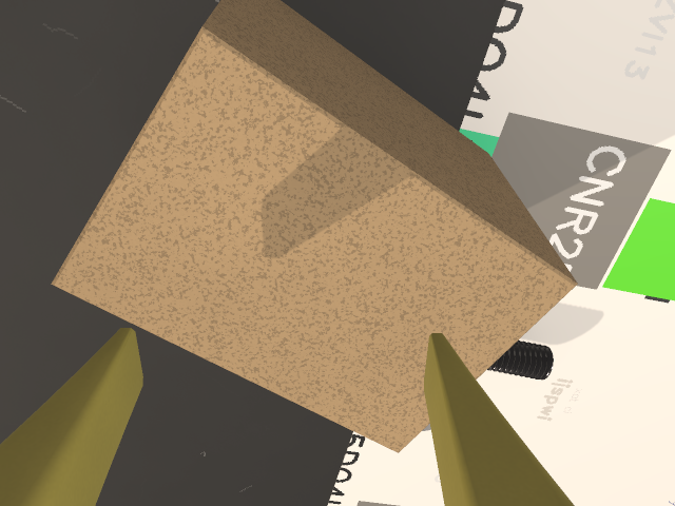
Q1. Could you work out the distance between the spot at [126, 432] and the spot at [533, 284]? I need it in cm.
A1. 23 cm

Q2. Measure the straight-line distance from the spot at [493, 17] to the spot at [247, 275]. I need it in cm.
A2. 13.1 cm

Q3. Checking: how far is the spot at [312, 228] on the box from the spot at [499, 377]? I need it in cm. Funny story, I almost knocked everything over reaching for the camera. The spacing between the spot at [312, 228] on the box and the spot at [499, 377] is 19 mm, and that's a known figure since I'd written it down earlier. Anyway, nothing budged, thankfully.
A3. 19 mm can't be right. It looks like about 18.6 cm.

